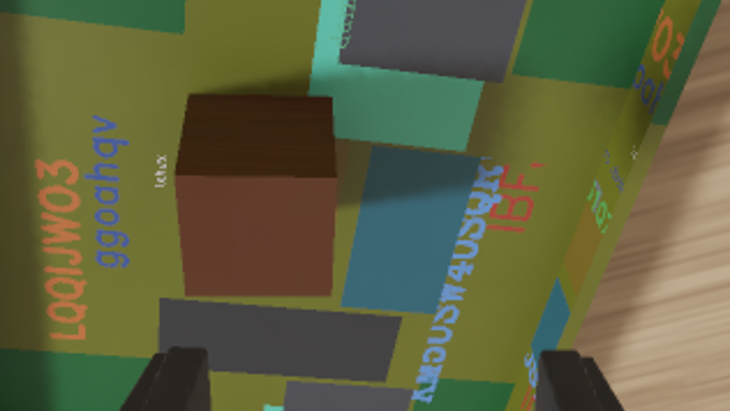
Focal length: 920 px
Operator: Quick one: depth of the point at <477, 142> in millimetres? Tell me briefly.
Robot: Estimated at 216mm.
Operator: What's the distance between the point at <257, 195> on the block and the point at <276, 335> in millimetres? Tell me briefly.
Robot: About 77mm.
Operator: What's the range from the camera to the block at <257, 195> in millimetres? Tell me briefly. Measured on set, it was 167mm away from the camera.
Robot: 167mm.
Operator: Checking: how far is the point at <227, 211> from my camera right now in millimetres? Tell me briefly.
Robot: 169mm from the camera.
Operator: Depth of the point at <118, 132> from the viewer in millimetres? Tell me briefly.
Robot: The camera is 191mm from the point at <118, 132>.
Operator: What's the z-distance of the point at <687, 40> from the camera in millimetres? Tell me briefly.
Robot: The camera is 171mm from the point at <687, 40>.
